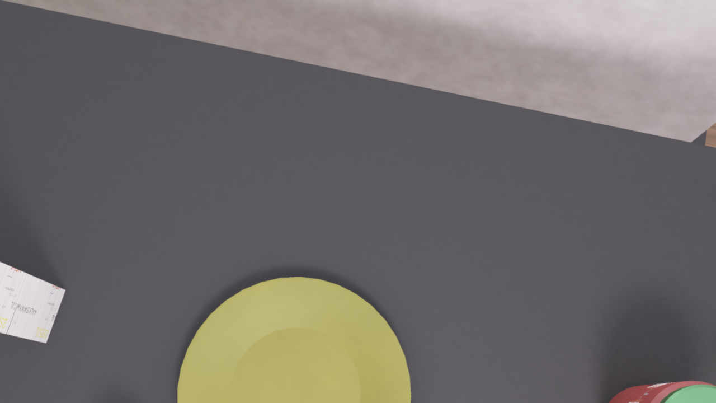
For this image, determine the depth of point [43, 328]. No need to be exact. 75 cm
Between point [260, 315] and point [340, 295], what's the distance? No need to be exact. 7 cm
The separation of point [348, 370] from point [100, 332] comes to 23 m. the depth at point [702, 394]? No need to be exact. 63 cm
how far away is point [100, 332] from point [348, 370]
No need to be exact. It looks closer to 23 cm, so I'd double-check that 23 m.
